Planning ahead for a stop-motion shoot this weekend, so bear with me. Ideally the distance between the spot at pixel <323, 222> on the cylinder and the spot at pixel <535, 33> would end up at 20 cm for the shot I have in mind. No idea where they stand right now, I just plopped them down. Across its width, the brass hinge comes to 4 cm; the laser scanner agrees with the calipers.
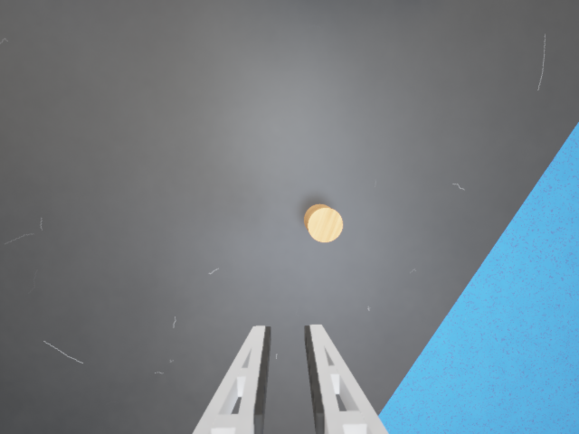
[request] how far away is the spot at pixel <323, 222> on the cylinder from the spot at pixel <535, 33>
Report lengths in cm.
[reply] about 21 cm
